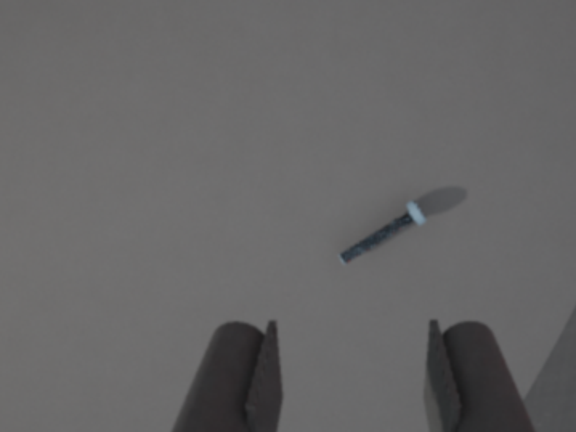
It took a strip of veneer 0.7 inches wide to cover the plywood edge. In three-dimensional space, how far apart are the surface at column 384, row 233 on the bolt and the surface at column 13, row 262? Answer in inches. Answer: 6.6 inches.
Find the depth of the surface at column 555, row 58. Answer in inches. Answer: 6.6 inches.
